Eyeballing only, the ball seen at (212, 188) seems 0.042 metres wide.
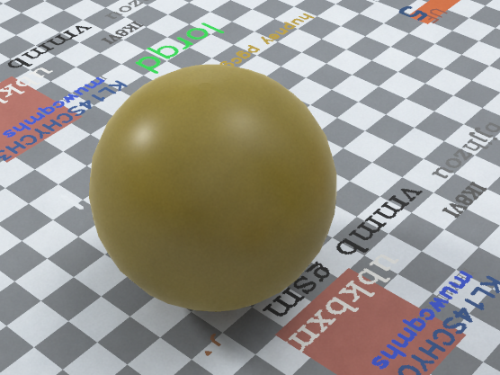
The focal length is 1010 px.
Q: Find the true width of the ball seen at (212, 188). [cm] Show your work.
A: Distance ≈ 28.4 cm
Endpoints: (117, 109), (308, 265)
Span in pixels = √((308 − 117)² + (265 − 109)²) = 247 px
Actual span = distance × span in pixels / focal length = 28.4 × 247 / 1010 = 6.9 cm
